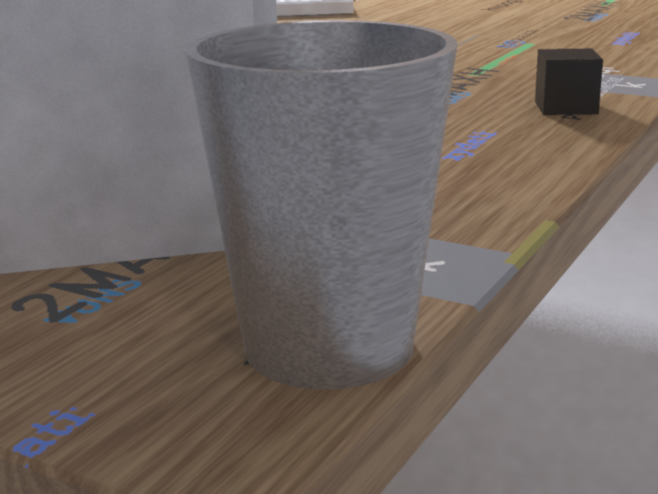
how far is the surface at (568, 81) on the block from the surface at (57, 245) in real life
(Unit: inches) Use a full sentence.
The segment joining the surface at (568, 81) on the block and the surface at (57, 245) has a length of 12.5 inches.

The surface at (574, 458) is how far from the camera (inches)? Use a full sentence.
The distance between the lens and the surface at (574, 458) is 68.4 inches.

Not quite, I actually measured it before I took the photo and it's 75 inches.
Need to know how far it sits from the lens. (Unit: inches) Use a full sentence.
The camera is separated from the surface at (574, 458) by 75 inches.

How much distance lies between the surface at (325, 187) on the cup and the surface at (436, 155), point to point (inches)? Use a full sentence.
A straight line from the surface at (325, 187) on the cup to the surface at (436, 155) would be 1.6 inches long.

